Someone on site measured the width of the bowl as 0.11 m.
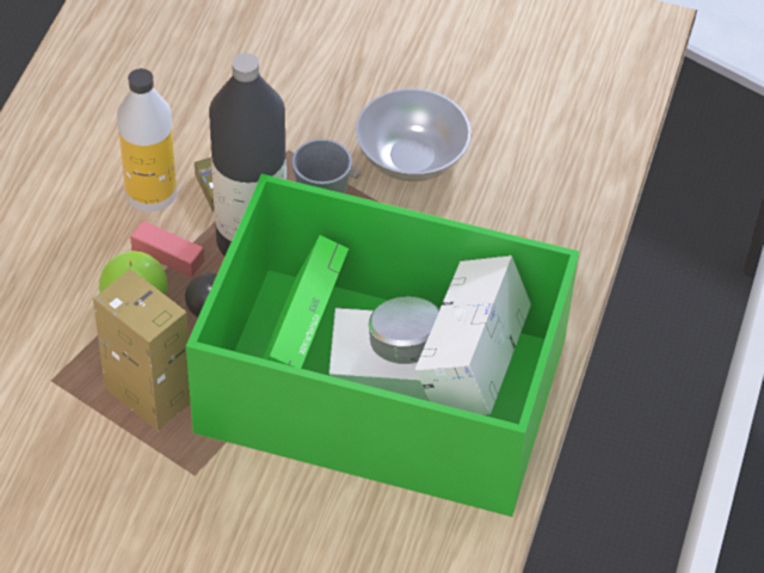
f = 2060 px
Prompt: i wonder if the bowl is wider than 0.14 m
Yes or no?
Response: No

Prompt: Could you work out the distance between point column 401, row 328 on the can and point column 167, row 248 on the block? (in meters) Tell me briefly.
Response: I get 0.27 m.

